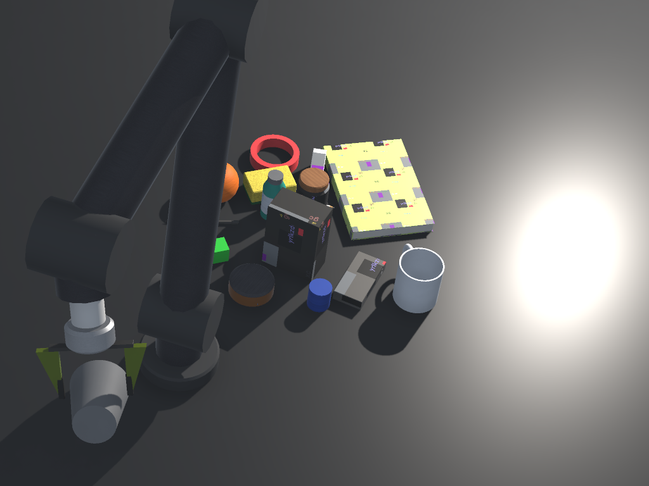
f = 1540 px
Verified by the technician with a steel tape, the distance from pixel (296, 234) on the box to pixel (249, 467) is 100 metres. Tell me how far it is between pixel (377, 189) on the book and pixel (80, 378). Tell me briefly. Around 0.98 metres.
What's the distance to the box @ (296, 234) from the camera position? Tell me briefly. The depth is 2.84 metres.
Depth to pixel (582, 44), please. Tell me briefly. The depth is 3.5 metres.
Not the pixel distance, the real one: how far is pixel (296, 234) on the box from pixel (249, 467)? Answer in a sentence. Roughly 0.47 metres. The 100 metres figure must have the wrong number or unit.
